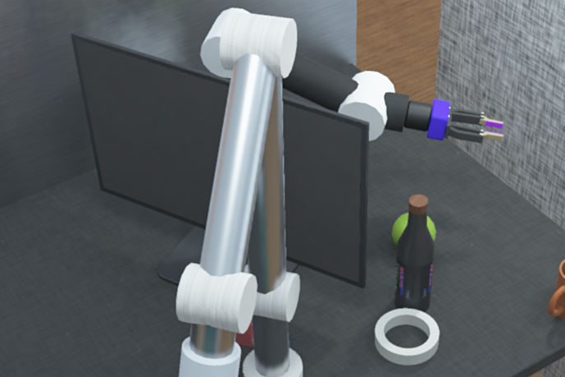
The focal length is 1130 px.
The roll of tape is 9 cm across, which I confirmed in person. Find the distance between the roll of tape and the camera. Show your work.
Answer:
True span = 9.0 cm (your figure)
Edge pixels: (375, 337), (438, 337)
Span in the image = 438 − 375 = 63 px
Depth = focal length × true span ÷ span in the image = 1130 × 9.0 ÷ 63 = 161.4 cm
